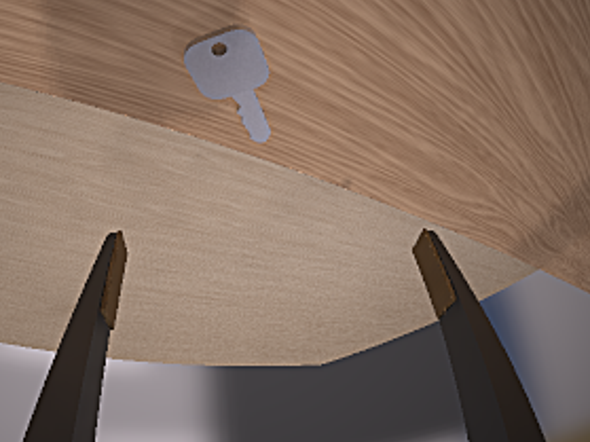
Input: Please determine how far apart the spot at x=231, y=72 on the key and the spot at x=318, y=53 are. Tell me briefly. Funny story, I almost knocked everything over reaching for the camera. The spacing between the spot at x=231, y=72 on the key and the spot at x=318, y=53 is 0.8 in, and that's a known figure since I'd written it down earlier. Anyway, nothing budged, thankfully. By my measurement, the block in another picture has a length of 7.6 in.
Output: It comes to 0.8 in.
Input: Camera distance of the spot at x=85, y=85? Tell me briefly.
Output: Depth: 2.8 in.
